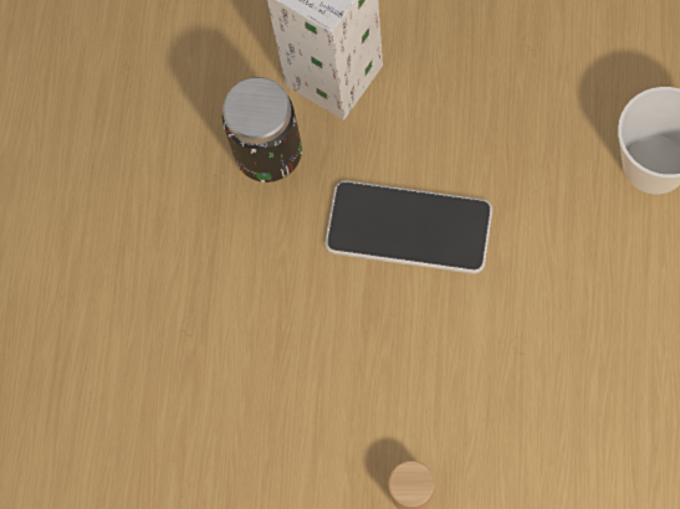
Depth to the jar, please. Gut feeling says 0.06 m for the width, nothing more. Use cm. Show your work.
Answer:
Physical size ≈ 6.3 cm
Edges: (229, 140), (295, 118)
Apparent size = √((295 − 229)² + (140 − 118)²) = 70 px
Focal length ≈ 1550 px
Depth = focal length × physical size / apparent size = 1550 × 6.3 / 70 = 139.5 cm
